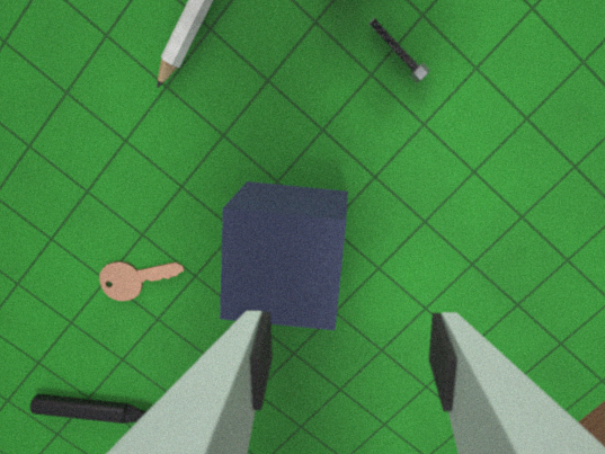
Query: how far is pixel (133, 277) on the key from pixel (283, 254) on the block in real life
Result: 109 mm
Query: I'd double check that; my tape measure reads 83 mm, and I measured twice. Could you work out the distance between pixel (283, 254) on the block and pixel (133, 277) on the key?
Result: 83 mm
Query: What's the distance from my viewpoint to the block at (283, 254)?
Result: 176 mm
